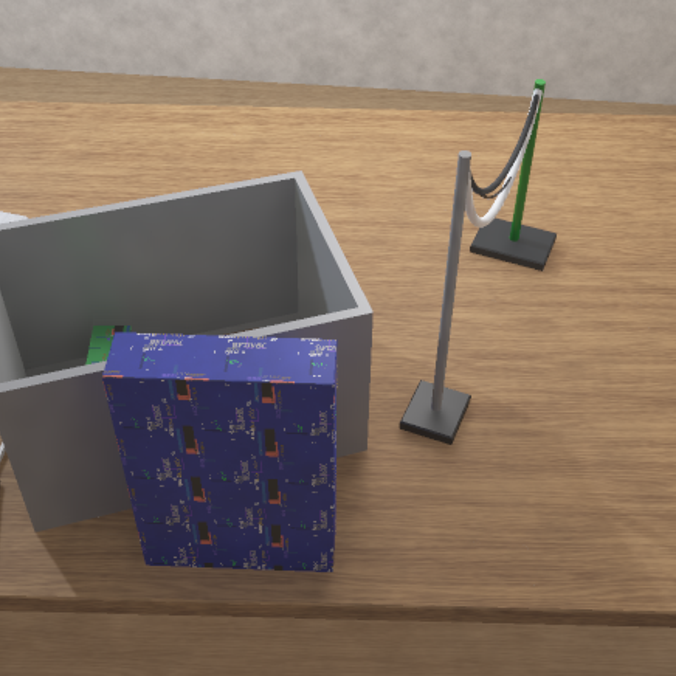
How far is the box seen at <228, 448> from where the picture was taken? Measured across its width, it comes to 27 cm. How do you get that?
Physical size ≈ 27.0 cm, as given
Edges: (120, 448), (336, 456)
Apparent size = √((336 − 120)² + (456 − 448)²) = 216 px
Focal length ≈ 990 px
Distance = focal length × physical size / apparent size = 990 × 27.0 / 216 = 123.8 cm
